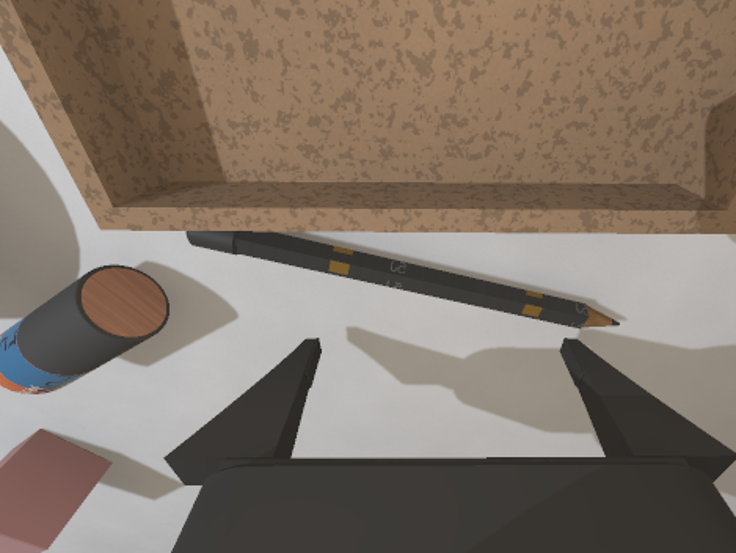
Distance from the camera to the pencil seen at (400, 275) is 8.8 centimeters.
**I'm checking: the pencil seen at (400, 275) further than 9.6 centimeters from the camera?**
nope

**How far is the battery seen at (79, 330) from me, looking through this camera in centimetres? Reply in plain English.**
9.3 centimeters.

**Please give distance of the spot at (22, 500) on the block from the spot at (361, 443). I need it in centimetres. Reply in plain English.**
12.2 centimeters

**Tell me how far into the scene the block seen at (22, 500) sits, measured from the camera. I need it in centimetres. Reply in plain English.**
The camera is 14.7 centimeters from the block seen at (22, 500).

